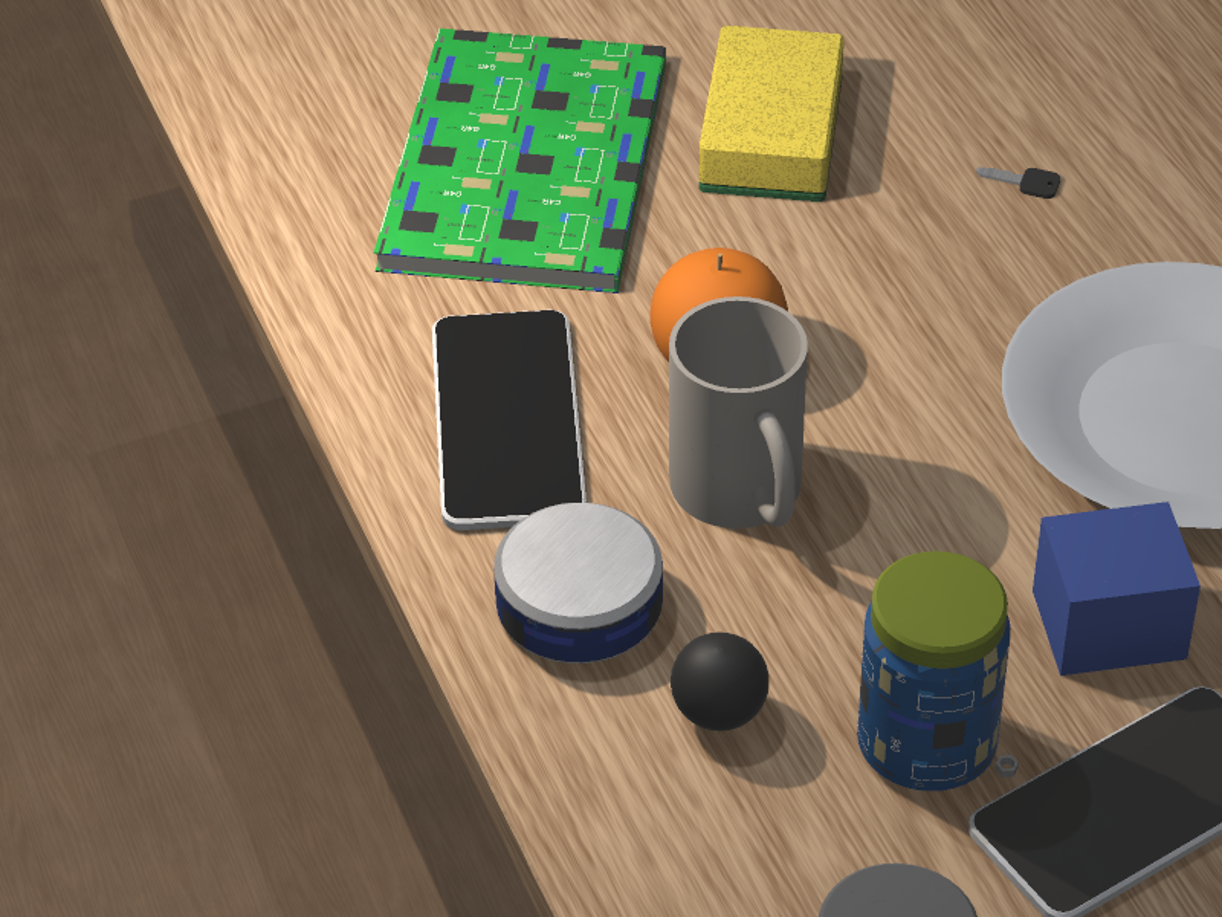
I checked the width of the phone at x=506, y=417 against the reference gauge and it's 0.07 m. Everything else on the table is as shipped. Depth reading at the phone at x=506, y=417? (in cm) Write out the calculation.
Actual size ≈ 7.0 cm (as stated)
Edge pixels: (437, 424), (575, 415)
Size in the image = sqrt((575 - 437)^2 + (424 - 415)^2) = 138 px
Focal length ≈ 3160 px
Distance from the camera = focal length * actual size / size in the image = 3160 * 7.0 / 138 = 160.3 cm
